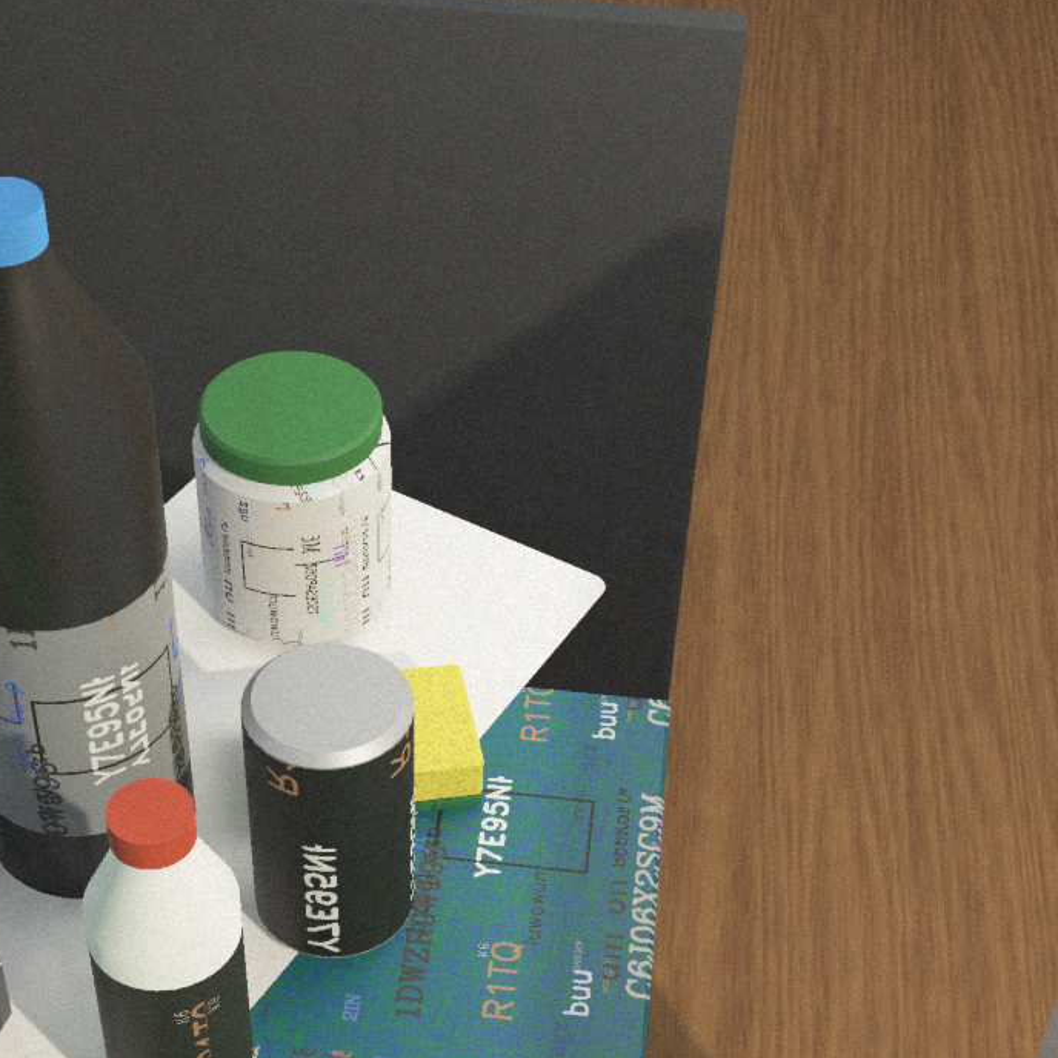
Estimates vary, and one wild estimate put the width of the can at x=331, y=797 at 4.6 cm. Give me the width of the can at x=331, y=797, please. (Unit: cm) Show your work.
Depth ≈ 83.4 cm
Edges: (248, 800), (414, 800)
Size in pixels = 414 - 248 = 166 px
Focal length ≈ 2160 px
Actual size = depth * size in pixels / focal length = 83.4 * 166 / 2160 = 6.4 cm
